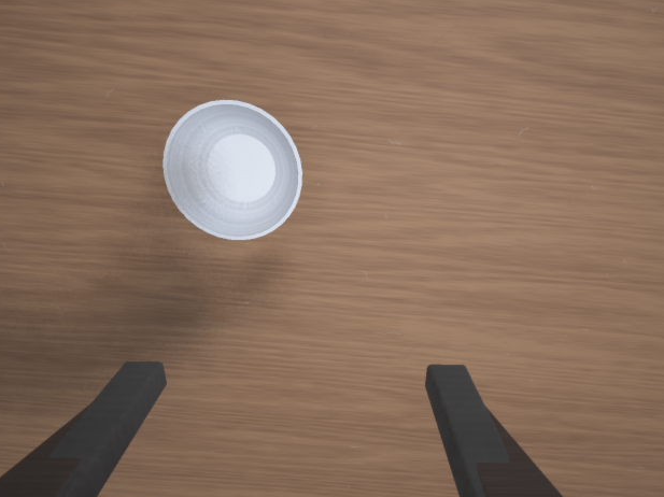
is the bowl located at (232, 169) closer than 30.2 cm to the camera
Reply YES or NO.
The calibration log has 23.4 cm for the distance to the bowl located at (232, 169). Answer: YES
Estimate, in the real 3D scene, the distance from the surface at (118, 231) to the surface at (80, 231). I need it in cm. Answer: Straight line: 2.7 cm.
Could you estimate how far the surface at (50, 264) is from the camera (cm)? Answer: That's 26.2 cm.
